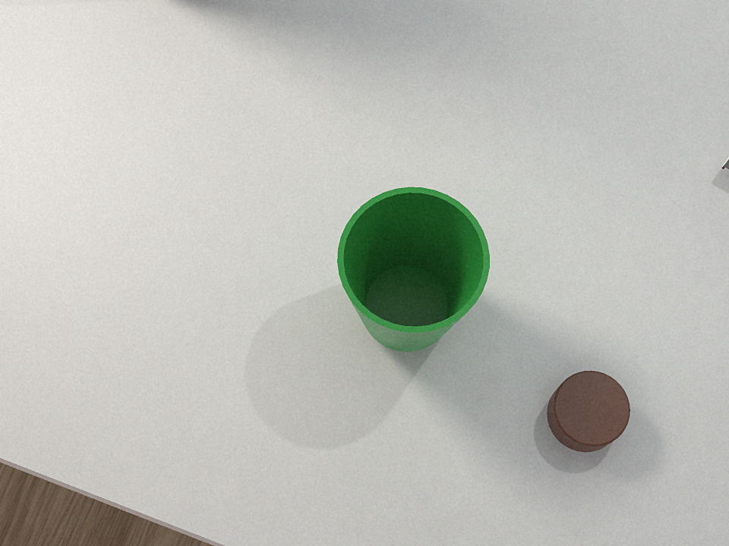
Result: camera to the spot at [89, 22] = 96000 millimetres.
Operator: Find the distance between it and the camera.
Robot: About 690 millimetres, going by the photo. Is 96000 millimetres a typo?
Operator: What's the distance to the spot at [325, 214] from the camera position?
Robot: 656 millimetres.
